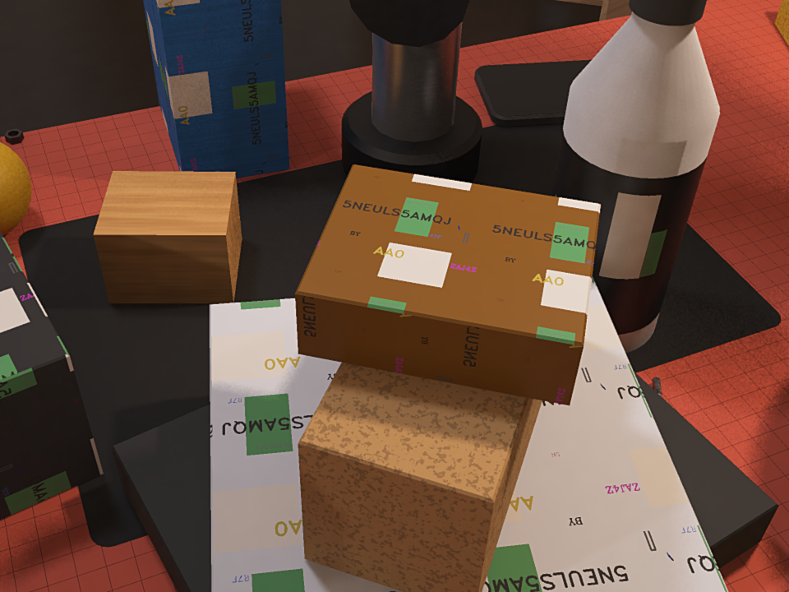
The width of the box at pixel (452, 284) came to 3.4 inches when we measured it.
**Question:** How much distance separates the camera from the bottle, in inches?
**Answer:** about 15.8 inches

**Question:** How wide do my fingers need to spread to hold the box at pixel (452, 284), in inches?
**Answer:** 3.4 inches

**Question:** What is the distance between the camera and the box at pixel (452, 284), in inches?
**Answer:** about 11.7 inches

